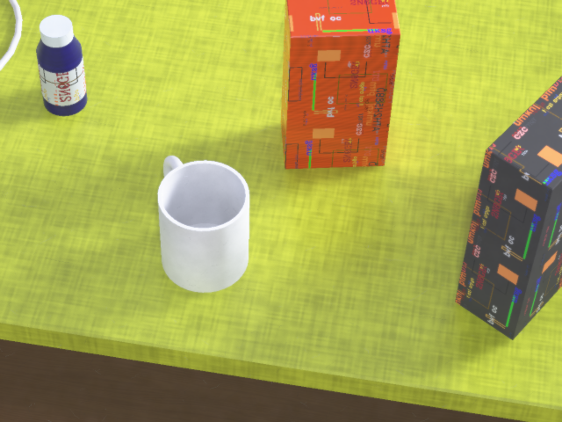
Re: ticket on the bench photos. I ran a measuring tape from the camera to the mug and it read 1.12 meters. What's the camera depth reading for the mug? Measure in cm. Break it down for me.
Distance = 112.0 cm, as given
So the depth is 112.0 cm.
